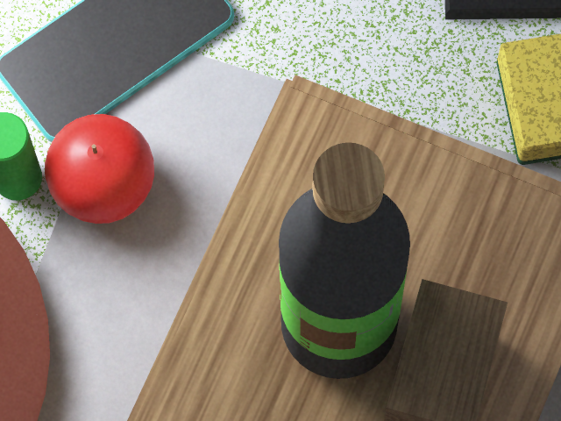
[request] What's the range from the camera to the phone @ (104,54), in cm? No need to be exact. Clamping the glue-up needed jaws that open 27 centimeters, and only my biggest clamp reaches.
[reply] 139 centimeters, roughly.
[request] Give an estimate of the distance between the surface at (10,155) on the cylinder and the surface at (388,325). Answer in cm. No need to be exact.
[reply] About 32 centimeters apart.
